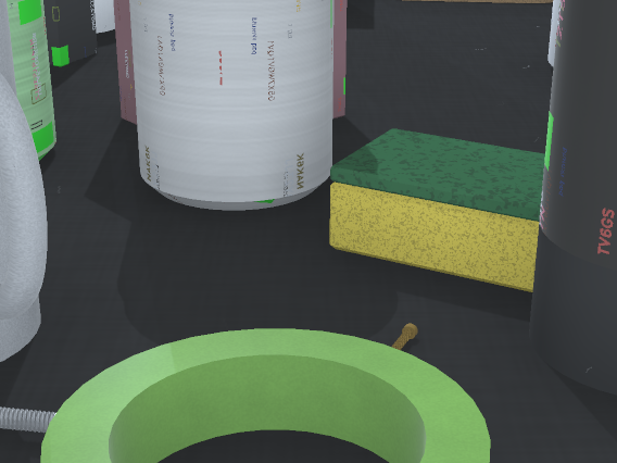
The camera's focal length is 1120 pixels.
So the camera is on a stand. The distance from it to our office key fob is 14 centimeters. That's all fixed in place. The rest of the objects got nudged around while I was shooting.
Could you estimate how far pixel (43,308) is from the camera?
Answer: 38 centimeters.
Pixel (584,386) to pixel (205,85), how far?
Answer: 19 centimeters.
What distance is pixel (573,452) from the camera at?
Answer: 30 centimeters.
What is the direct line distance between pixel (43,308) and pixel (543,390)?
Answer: 17 centimeters.
